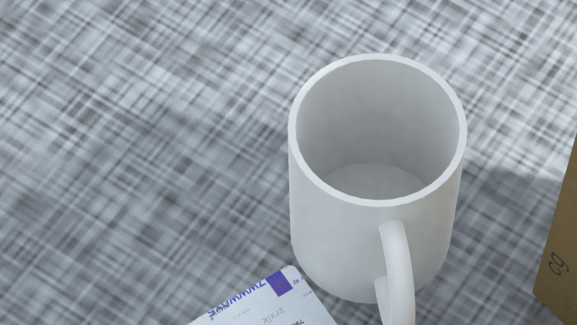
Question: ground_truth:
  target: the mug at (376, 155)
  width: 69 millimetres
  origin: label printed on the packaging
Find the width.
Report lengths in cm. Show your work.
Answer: True size ~ 6.9 cm (as stated)
Answer: 6.9 cm
